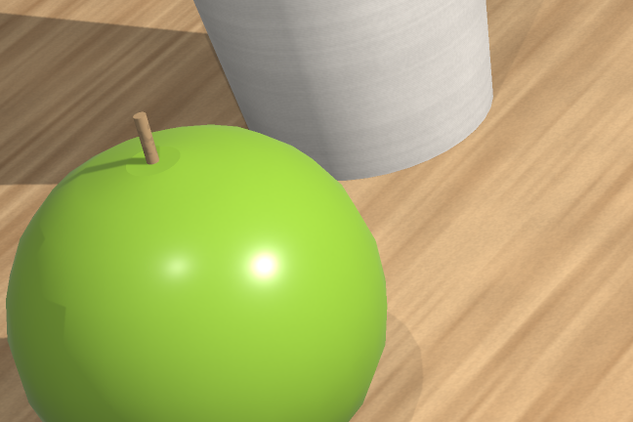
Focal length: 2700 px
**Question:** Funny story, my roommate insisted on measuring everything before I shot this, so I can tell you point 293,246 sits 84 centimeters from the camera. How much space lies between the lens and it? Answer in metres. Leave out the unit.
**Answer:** 0.84

